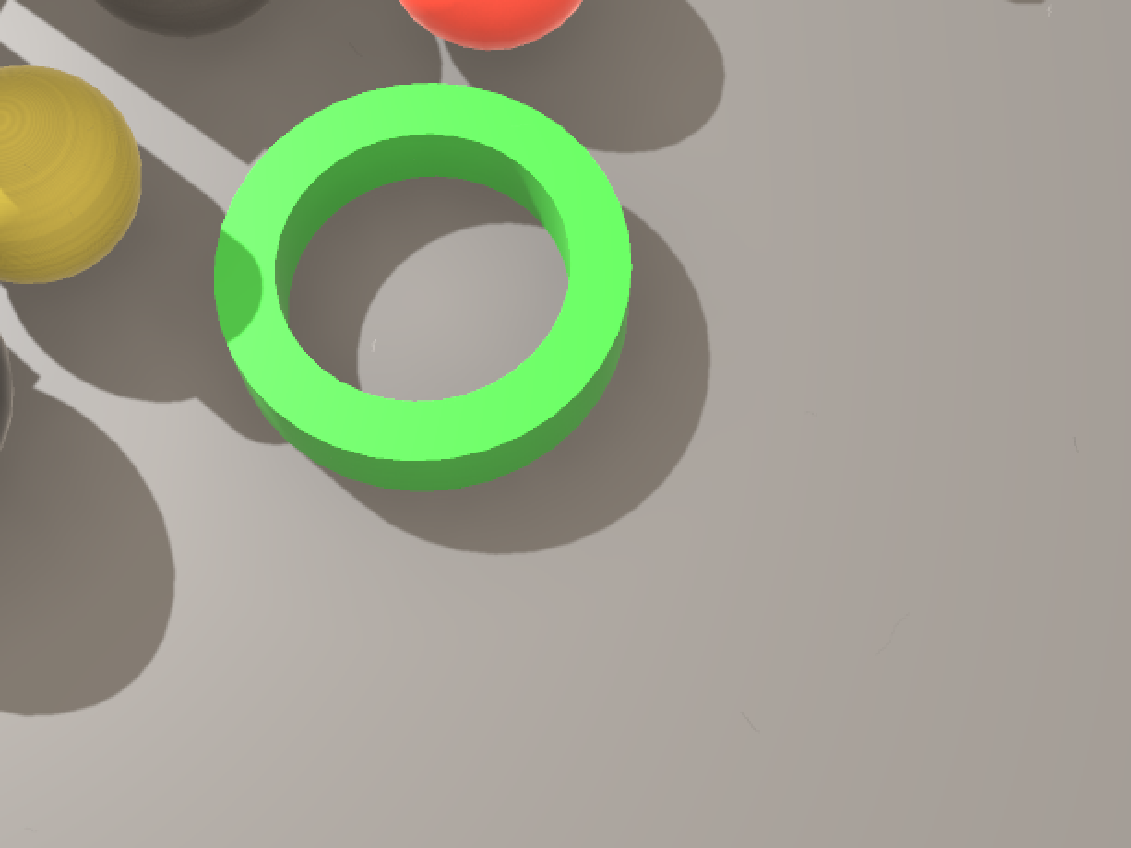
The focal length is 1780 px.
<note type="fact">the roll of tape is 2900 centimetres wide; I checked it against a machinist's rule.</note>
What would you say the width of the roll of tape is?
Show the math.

2900 centimetres can't be right, so I'll go by the picture.
Distance ≈ 45.3 cm
Edge pixels: (214, 287), (630, 287)
Size in pixels = 630 - 214 = 416 px
Physical size = distance × size in pixels / focal length = 45.3 × 416 / 1780 = 10.6 cm
